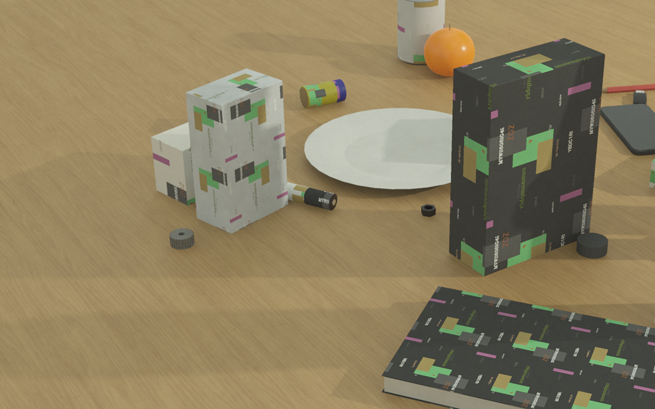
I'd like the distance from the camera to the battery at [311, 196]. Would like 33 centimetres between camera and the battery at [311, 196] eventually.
144 centimetres
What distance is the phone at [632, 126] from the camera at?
162 centimetres
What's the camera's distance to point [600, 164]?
154 centimetres
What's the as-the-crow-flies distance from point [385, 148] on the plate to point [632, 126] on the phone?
34 centimetres
